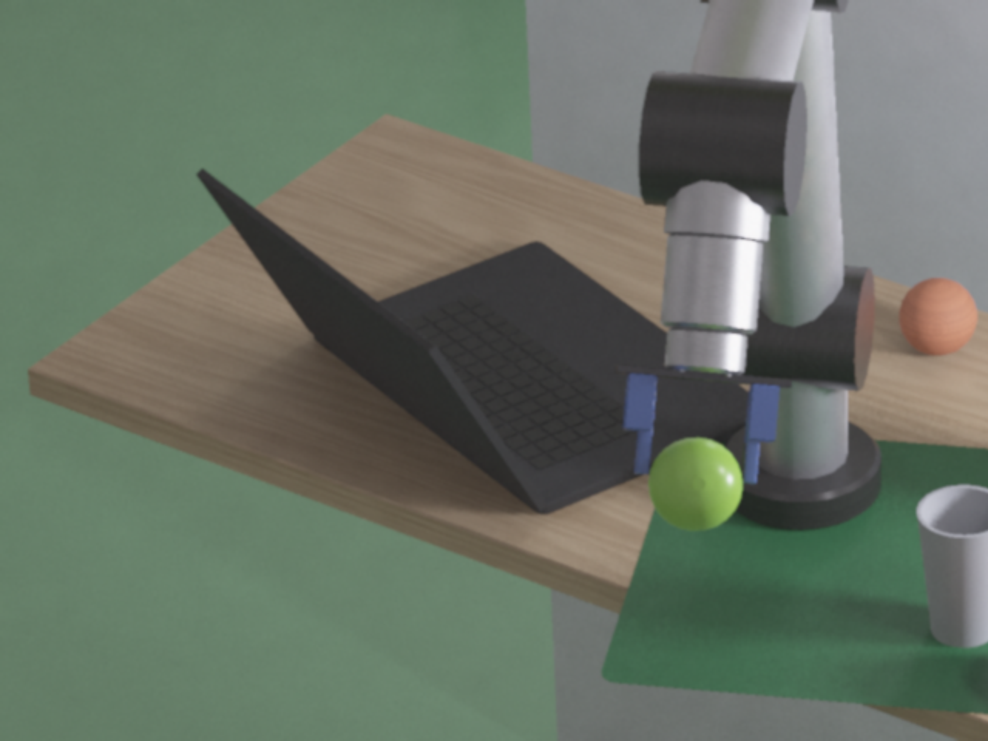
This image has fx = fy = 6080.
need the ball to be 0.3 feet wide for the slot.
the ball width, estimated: 0.2 feet
